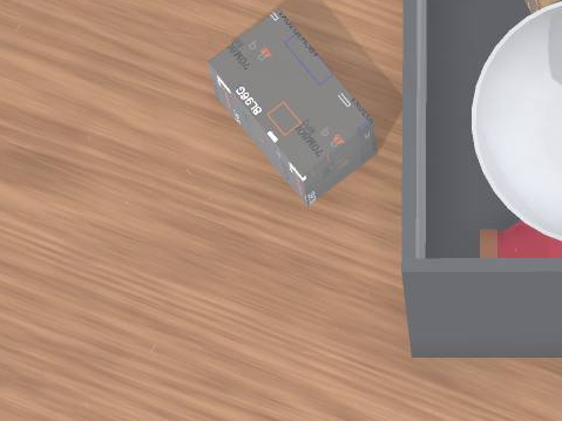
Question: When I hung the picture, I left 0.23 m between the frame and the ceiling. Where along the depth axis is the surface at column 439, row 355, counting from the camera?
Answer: I'd estimate 3.19 m.

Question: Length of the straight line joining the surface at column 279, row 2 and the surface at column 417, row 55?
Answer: roughly 0.27 m

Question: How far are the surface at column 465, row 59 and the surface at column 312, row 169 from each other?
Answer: Straight line: 0.17 m.

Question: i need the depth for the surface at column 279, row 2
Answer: It's about 3.29 m away.

